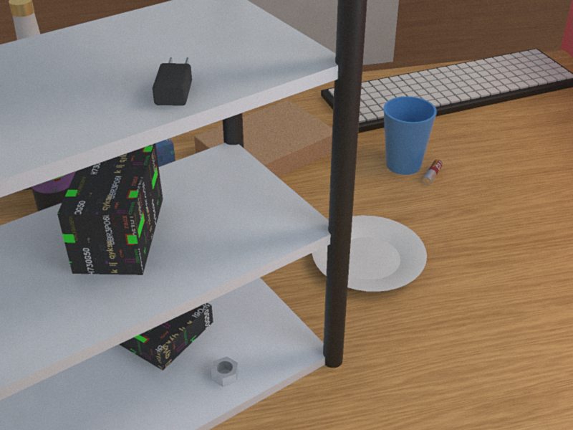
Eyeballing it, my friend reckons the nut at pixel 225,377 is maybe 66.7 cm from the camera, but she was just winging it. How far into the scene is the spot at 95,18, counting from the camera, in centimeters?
366.3
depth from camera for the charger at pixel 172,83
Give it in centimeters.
52.4
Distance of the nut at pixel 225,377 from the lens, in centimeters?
75.8
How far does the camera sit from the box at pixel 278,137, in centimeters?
109.4
